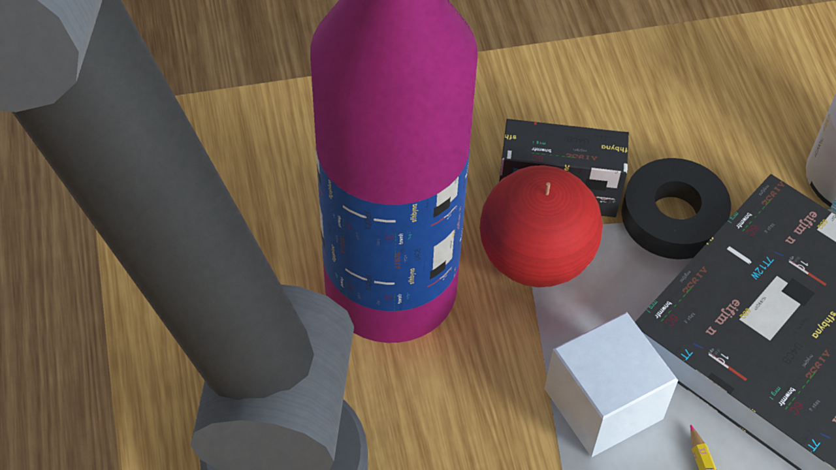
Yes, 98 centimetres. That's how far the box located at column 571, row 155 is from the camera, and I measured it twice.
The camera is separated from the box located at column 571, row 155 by 98 centimetres.
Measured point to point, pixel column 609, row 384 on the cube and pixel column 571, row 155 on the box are 19 centimetres apart.
